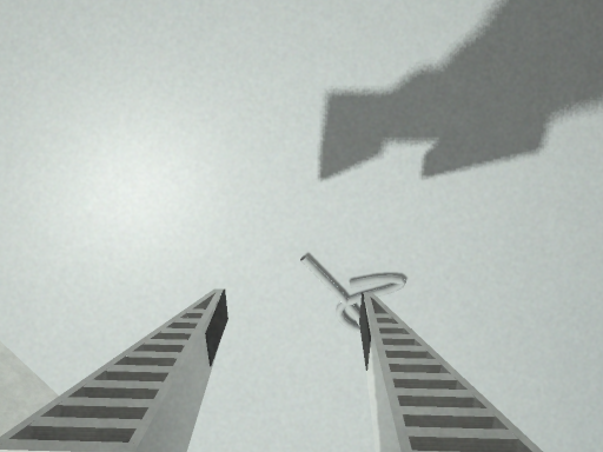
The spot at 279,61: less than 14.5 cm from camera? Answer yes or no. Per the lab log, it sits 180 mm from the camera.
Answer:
no
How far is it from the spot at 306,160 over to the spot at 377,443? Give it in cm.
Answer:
Straight line: 14.1 cm.
